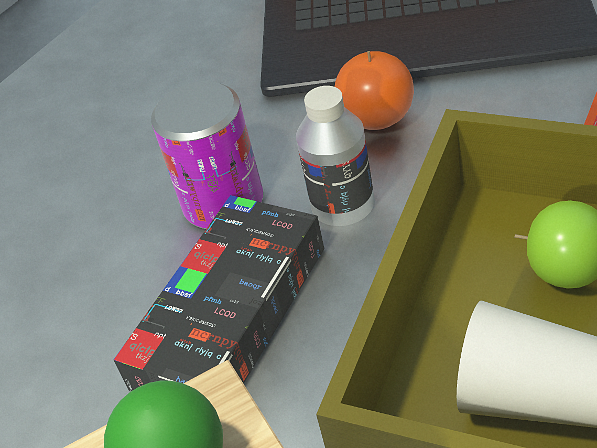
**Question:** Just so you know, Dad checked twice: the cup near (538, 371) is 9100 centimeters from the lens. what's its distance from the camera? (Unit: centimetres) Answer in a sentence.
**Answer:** It looks closer to 60.4 centimeters, so I'd double-check that 9100 centimeters.

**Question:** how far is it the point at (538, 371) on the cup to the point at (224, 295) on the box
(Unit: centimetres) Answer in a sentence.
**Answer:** They're about 24.3 centimeters apart.

